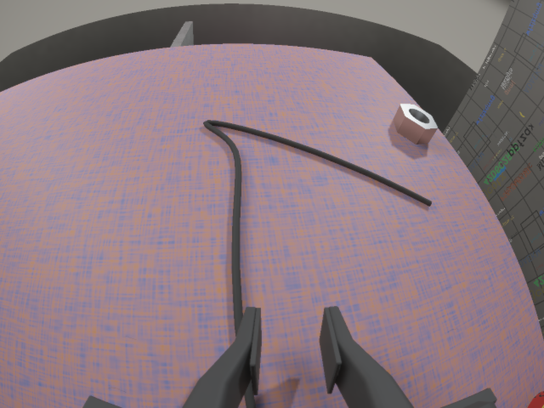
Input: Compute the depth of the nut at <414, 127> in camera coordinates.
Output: Estimated at 202 mm.
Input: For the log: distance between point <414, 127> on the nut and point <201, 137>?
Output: Straight line: 188 mm.
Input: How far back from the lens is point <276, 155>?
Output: 177 mm from the camera.
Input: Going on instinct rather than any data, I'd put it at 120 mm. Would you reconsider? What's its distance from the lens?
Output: It's 177 mm away.
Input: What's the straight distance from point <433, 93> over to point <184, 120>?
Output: roughly 2463 mm
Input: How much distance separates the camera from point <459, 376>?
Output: Somewhere near 94 mm.
